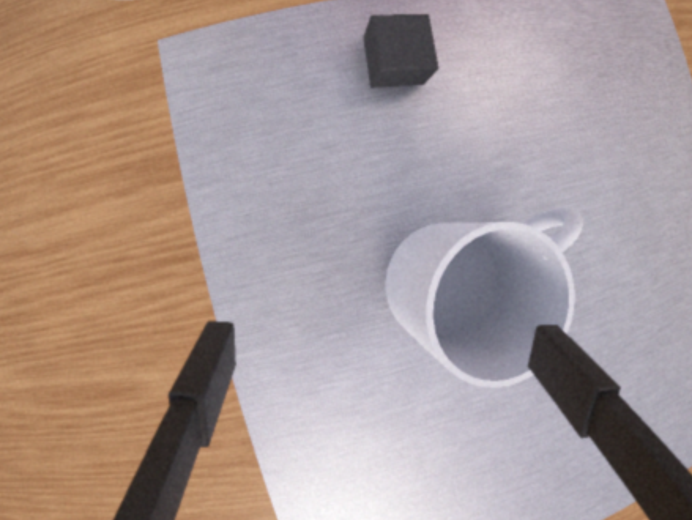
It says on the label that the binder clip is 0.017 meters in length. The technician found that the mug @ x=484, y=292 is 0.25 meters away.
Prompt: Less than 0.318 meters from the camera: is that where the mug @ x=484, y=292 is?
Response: Yes

